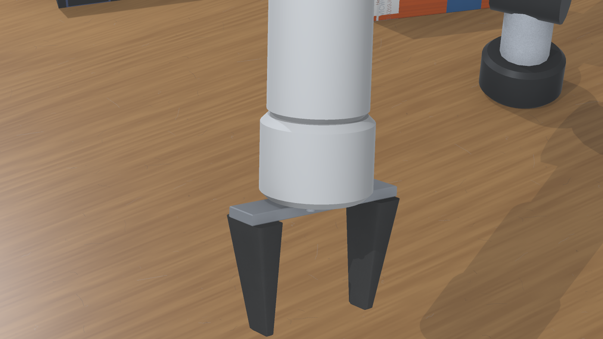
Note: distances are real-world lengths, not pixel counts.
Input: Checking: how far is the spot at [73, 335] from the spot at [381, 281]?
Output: The 3D distance between the spot at [73, 335] and the spot at [381, 281] comes to 0.214 m.
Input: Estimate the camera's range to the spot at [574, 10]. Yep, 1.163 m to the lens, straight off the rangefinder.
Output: The depth at the spot at [574, 10] is 1.163 m.
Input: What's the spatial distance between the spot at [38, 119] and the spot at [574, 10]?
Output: Measured in 3D, the distance from the spot at [38, 119] to the spot at [574, 10] is 0.461 m.
